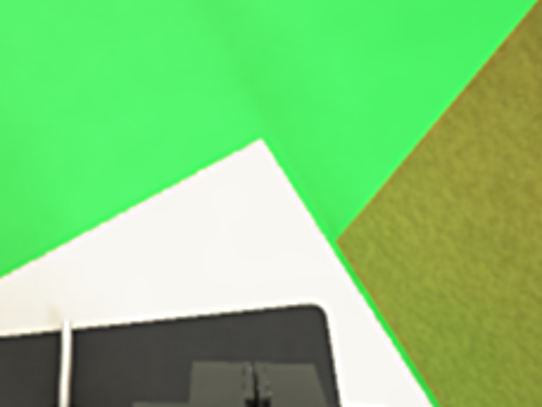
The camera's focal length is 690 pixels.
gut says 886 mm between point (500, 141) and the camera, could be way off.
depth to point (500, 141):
786 mm
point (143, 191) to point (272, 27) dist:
448 mm
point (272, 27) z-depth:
1495 mm
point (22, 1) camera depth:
1435 mm
